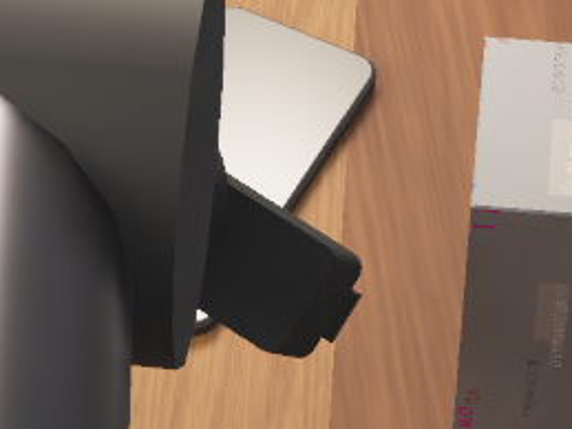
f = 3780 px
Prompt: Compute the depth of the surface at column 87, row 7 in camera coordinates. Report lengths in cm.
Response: 94.4cm

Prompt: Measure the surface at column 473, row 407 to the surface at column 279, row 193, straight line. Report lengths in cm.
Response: 19.4cm

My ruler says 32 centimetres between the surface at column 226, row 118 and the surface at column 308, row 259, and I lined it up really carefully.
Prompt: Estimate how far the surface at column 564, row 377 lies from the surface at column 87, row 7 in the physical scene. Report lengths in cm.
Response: 32.6cm

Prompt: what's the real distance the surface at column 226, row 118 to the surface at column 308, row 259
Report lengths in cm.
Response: 32cm

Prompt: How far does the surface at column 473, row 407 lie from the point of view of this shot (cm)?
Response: 123.3cm

